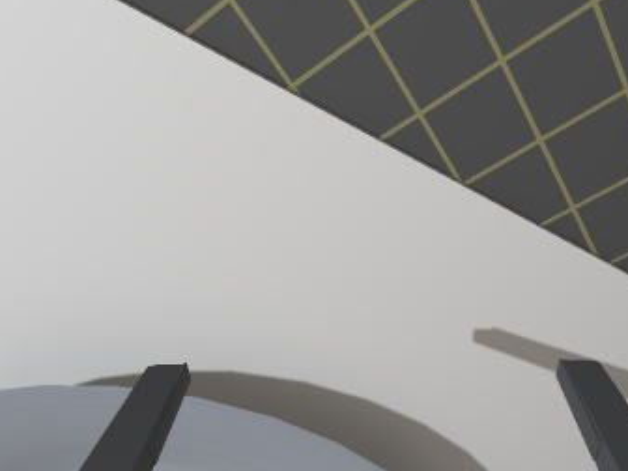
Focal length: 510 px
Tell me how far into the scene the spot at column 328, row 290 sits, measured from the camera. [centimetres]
It's about 15.2 cm away.
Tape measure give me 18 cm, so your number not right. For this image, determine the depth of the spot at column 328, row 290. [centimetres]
It's 18 cm, as stated.
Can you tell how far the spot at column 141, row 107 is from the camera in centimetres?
That's 15.7 cm.
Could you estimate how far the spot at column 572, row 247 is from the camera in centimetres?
It's 16.2 cm away.
